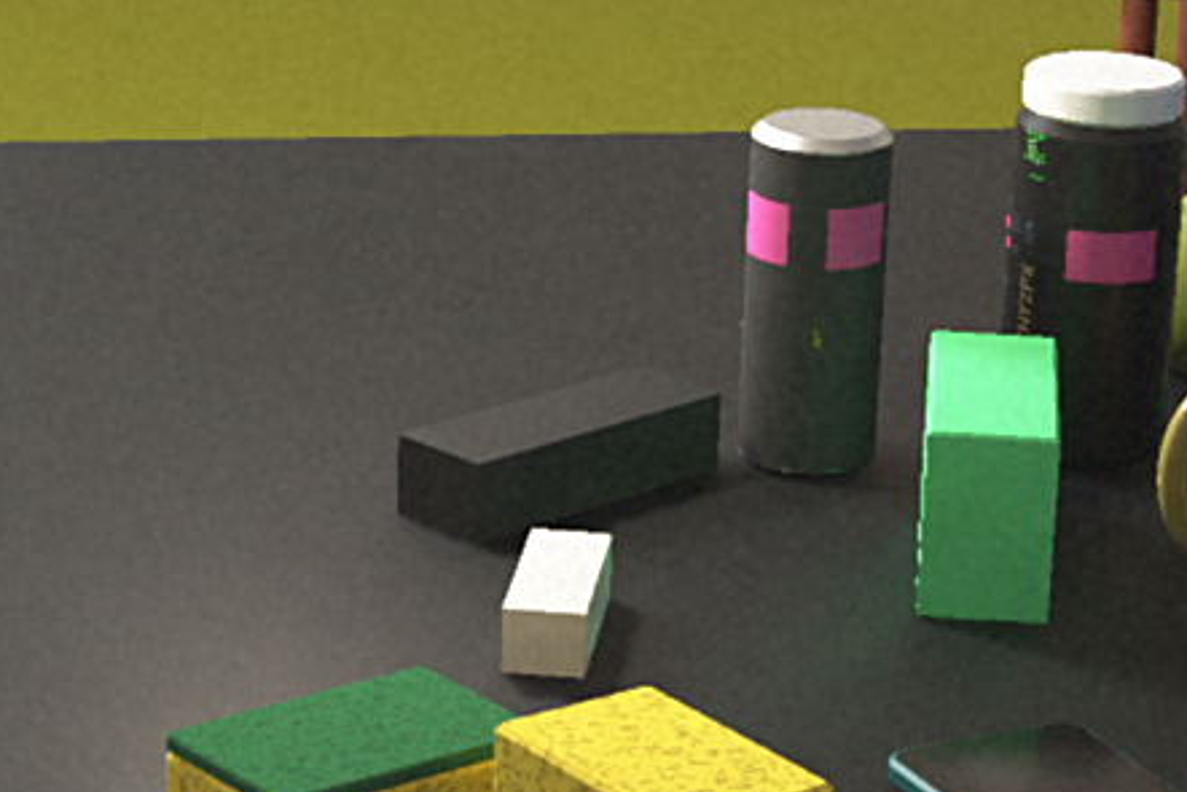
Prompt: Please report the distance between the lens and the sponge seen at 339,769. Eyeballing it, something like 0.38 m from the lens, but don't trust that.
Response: Approx. 1.32 m.

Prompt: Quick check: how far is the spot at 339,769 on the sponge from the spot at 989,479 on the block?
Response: Approx. 0.3 m.

